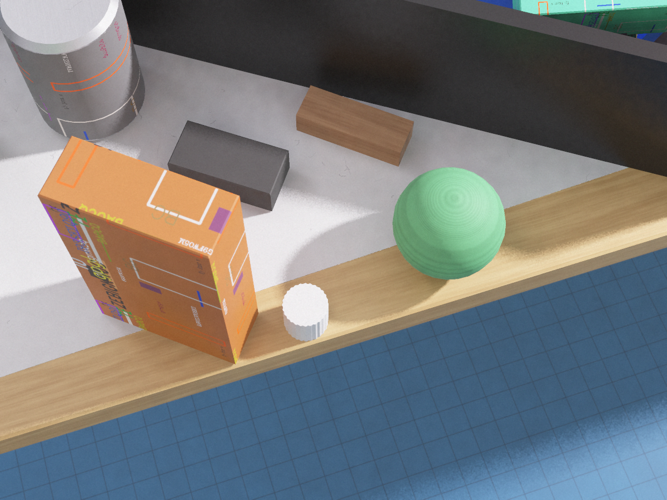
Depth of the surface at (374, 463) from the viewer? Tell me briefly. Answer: Depth: 137.6 cm.
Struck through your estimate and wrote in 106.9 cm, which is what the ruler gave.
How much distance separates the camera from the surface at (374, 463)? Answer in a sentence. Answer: That's 106.9 cm.
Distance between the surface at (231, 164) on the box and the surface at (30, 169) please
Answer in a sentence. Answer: It comes to 10.9 cm.
